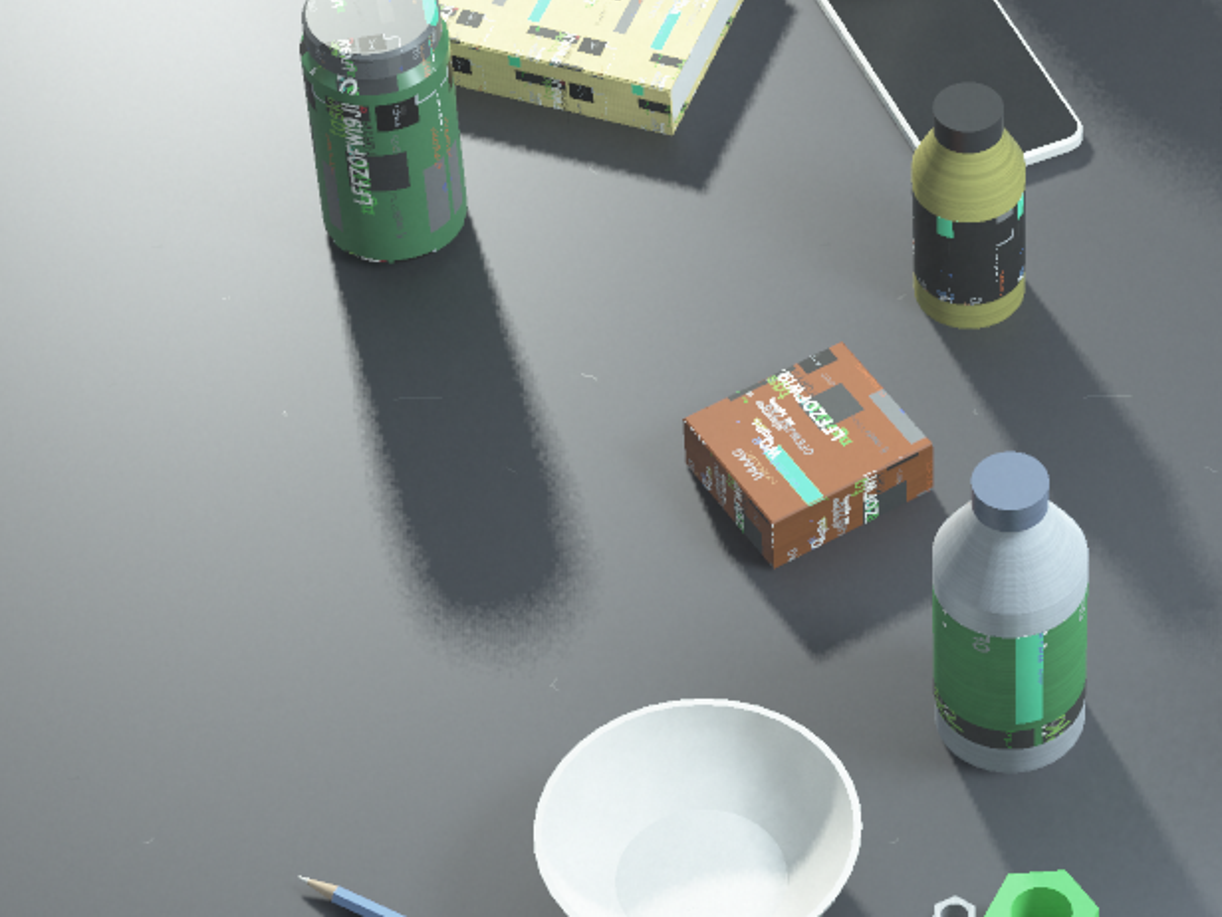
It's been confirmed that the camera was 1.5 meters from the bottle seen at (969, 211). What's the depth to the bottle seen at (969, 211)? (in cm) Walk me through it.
Depth = 150.0 cm (given)
There's nothing to calculate: the depth is 150.0 cm.
